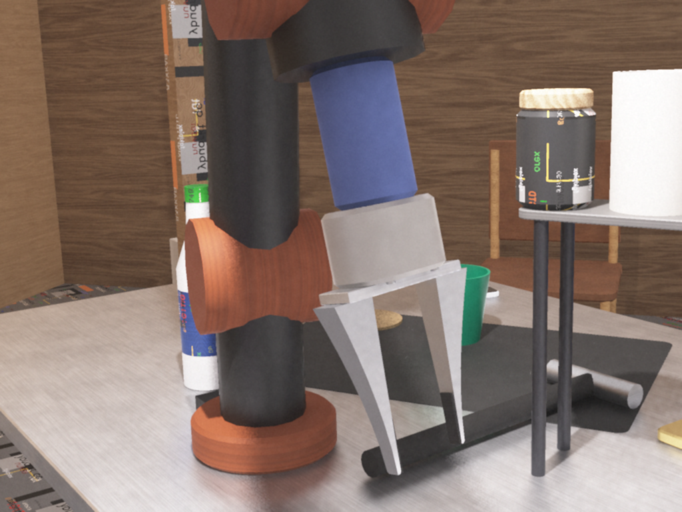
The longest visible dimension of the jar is 9.9 cm.
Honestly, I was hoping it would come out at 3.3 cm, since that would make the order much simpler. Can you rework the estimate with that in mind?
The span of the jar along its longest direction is 9.9 cm.
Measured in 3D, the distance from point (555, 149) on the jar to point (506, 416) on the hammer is 29.1 cm.
